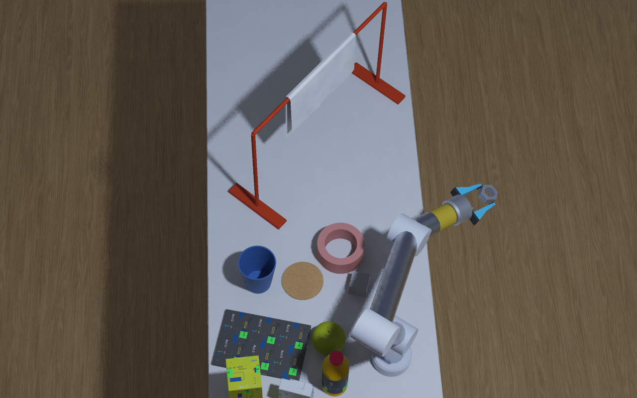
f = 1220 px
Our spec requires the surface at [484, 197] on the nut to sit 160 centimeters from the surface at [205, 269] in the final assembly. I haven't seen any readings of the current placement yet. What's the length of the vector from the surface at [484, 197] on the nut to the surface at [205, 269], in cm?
139 cm
